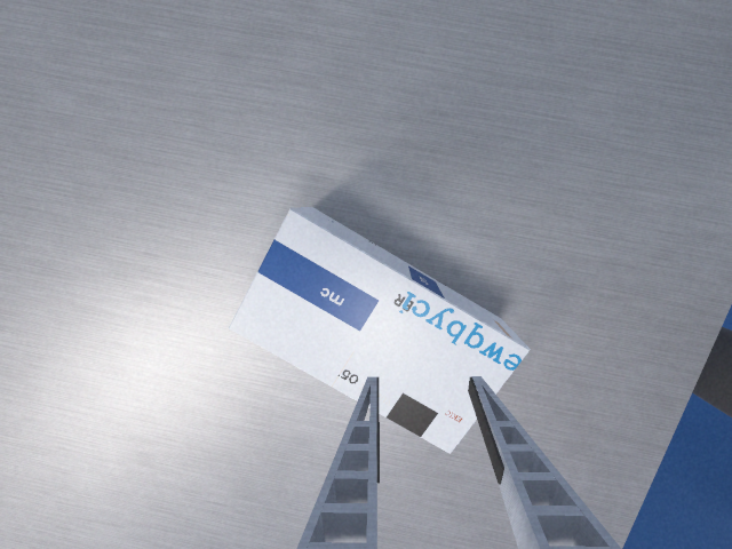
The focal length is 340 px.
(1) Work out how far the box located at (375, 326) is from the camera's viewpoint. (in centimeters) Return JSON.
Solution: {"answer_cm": 19.7}
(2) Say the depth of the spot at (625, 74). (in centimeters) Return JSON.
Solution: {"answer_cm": 20.9}
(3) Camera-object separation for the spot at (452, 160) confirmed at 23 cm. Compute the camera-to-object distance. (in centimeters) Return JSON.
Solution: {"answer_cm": 23}
